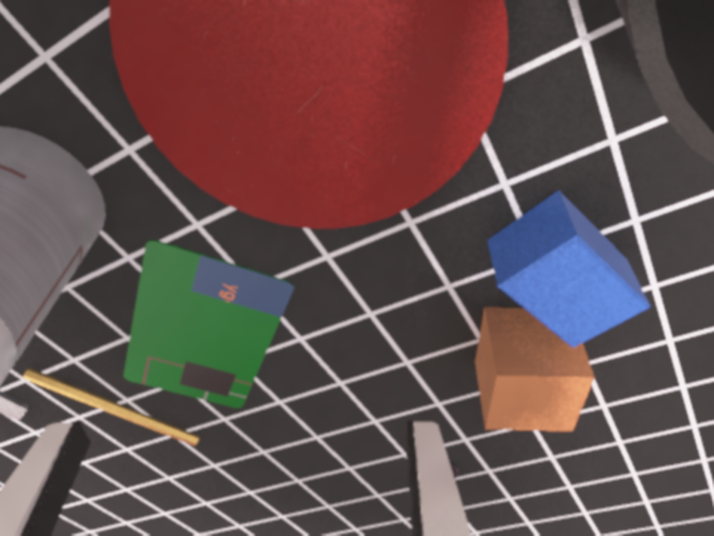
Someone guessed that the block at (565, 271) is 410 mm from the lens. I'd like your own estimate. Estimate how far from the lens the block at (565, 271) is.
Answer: About 160 mm.
